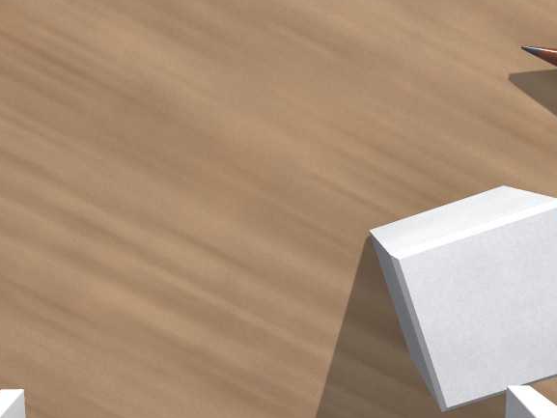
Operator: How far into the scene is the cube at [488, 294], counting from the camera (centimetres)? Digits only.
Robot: 15
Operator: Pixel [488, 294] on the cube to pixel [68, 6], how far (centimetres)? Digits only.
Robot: 13.9
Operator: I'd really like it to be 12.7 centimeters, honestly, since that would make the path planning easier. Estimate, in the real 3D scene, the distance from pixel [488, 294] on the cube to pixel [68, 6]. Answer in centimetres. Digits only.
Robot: 13.9
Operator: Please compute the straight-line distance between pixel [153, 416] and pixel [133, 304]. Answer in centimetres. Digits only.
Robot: 3.6
